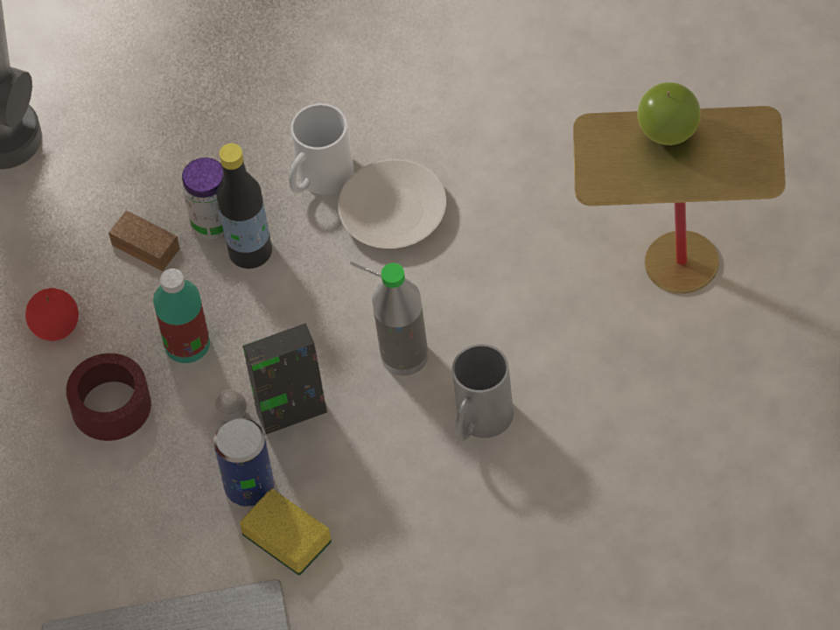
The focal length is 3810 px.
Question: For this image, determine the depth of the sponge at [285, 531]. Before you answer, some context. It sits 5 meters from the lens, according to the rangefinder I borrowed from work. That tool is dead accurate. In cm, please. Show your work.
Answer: Distance: about 500.0 cm (given)
Answer: 500.0 cm
